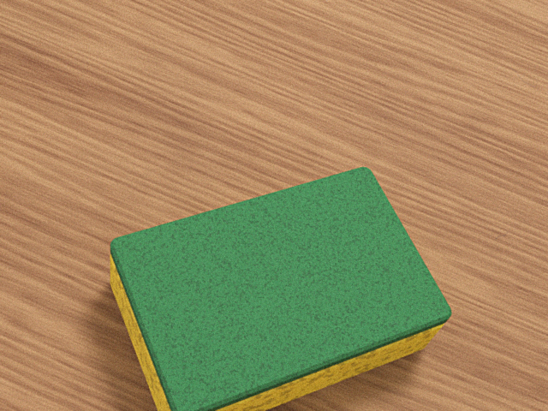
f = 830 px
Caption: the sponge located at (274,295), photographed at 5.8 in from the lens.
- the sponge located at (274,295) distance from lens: 5.8 in
